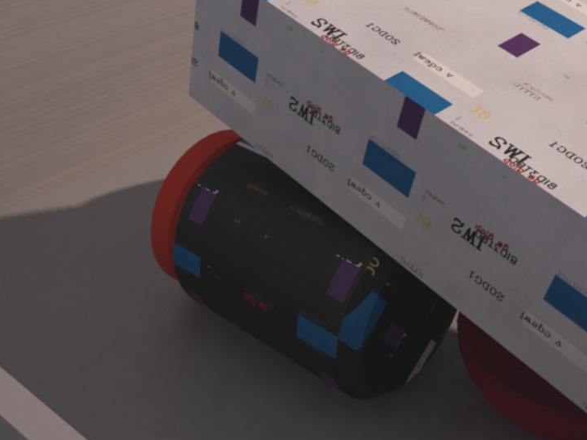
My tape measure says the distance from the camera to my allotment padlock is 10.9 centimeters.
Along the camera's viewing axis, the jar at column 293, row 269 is 33.6 centimeters out.
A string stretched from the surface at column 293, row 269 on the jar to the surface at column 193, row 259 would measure 5 centimeters.
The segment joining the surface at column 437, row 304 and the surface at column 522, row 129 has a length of 10.3 centimeters.
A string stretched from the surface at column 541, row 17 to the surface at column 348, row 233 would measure 9.8 centimeters.
